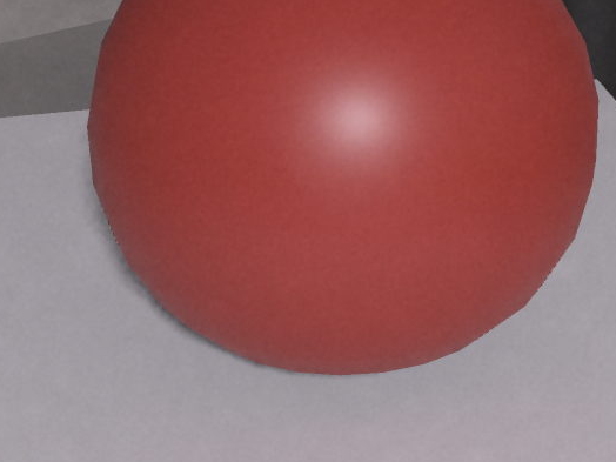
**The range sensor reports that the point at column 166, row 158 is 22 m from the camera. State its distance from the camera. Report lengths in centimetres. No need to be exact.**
22 m can't be right. It looks like about 22 centimetres.

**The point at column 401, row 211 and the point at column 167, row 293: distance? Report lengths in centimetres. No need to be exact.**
about 4 centimetres

